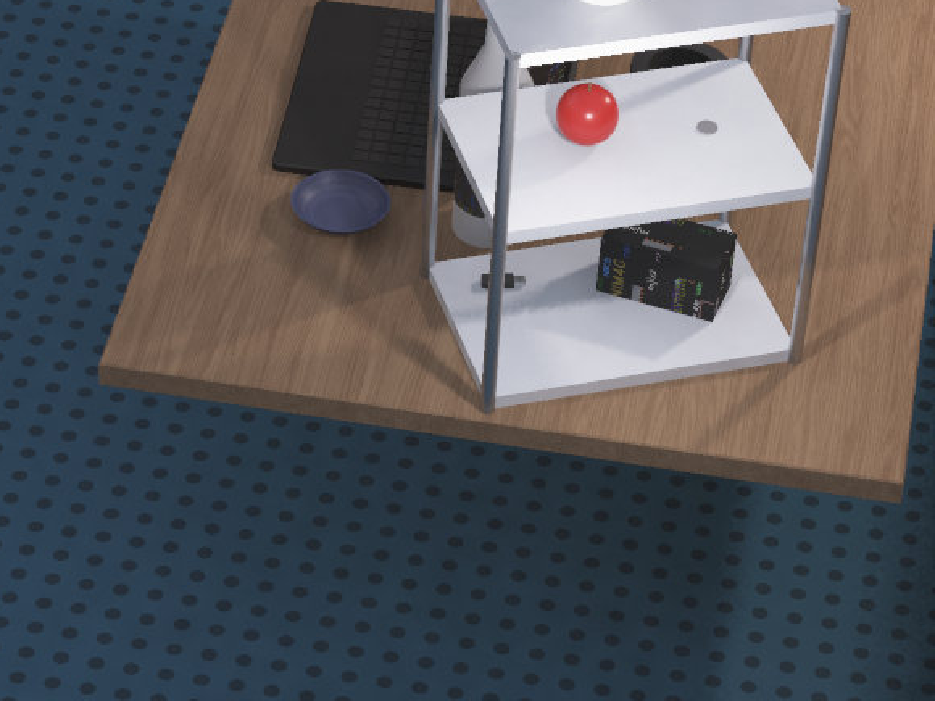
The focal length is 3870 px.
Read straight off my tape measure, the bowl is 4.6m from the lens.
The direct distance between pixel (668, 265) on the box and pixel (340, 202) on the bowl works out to 0.43m.
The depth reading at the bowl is 4.6m.
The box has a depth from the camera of 4.41m.
